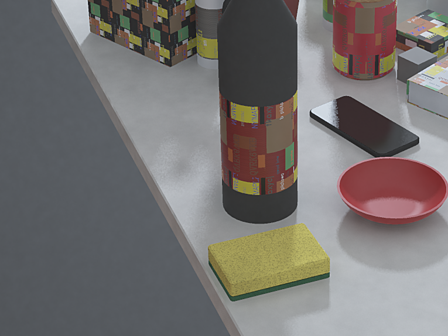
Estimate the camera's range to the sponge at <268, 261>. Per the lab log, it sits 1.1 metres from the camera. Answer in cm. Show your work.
Depth = 110.0 cm (given)
Answer: 110.0 cm
